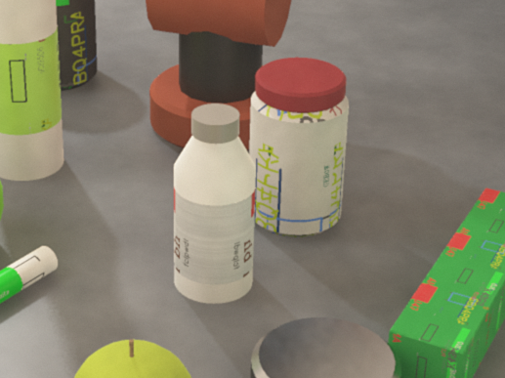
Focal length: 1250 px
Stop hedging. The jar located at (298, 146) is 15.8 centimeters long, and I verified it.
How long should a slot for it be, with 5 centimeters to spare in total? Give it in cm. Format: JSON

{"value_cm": 20.8}

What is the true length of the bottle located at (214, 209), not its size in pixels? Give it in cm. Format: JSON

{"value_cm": 16.7}

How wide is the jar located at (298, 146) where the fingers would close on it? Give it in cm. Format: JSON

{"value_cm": 8.2}

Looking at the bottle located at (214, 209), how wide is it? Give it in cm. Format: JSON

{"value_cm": 6.4}

